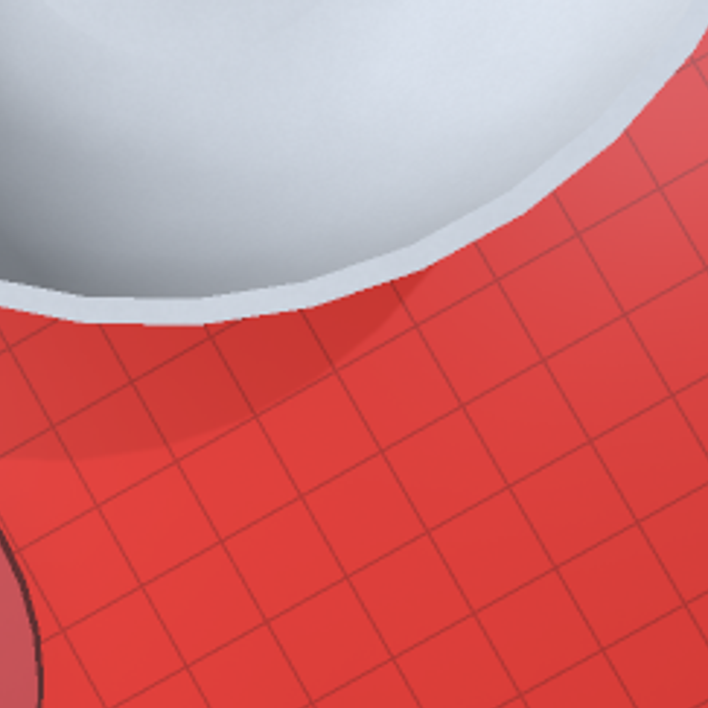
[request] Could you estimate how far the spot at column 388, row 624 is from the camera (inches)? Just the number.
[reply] 5.8
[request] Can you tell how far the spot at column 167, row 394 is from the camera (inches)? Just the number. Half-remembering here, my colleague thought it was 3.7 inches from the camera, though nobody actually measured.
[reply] 5.7
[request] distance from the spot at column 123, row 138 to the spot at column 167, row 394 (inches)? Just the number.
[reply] 1.6
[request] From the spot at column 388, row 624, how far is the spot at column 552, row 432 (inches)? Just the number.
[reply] 1.6
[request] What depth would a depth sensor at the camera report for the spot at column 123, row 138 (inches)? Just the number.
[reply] 5.5
